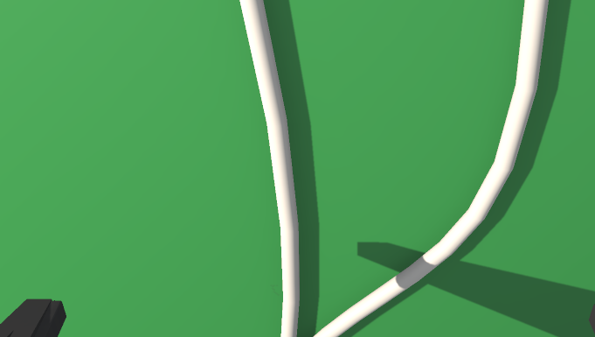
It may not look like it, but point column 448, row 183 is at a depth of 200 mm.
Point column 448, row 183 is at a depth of 200 mm.
